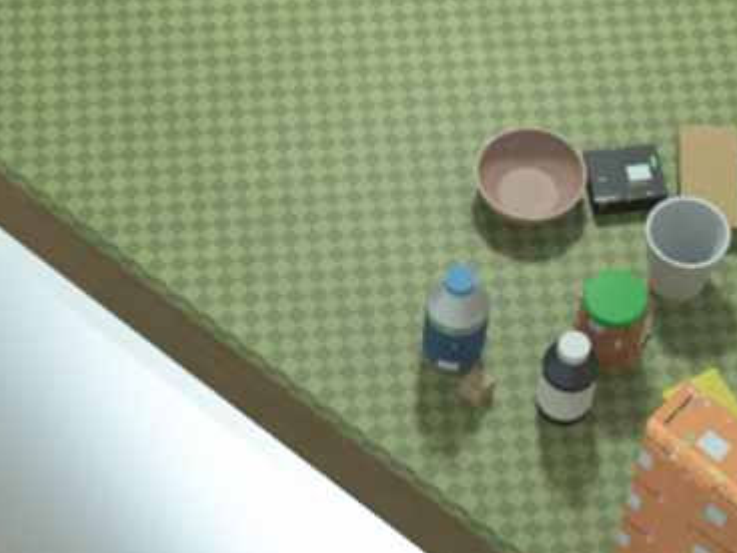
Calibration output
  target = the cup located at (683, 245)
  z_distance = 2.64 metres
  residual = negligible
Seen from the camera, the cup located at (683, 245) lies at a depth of 2.64 metres.
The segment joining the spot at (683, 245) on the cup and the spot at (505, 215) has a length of 0.21 metres.
